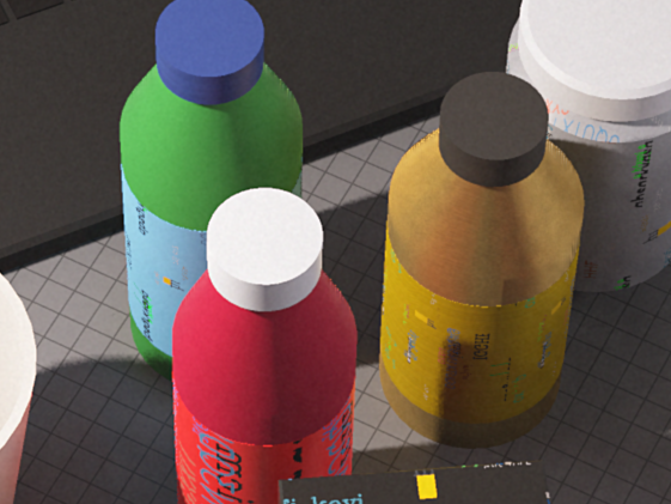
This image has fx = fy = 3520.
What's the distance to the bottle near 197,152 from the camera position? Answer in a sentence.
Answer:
The bottle near 197,152 sits 98.3 centimeters from the camera.
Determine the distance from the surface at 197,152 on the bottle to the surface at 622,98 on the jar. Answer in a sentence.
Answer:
From the surface at 197,152 on the bottle to the surface at 622,98 on the jar it is 12.5 centimeters.
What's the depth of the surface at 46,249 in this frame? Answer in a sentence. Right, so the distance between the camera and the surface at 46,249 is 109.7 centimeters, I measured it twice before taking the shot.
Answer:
The range from the camera to the surface at 46,249 is 109.7 centimeters.
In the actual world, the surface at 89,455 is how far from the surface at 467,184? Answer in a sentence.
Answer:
The segment joining the surface at 89,455 and the surface at 467,184 has a length of 16.1 centimeters.
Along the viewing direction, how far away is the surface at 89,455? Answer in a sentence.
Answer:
Measured from the camera, the surface at 89,455 is 106.3 centimeters away.
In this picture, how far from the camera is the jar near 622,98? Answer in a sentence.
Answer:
The jar near 622,98 is at a depth of 101.1 centimeters.
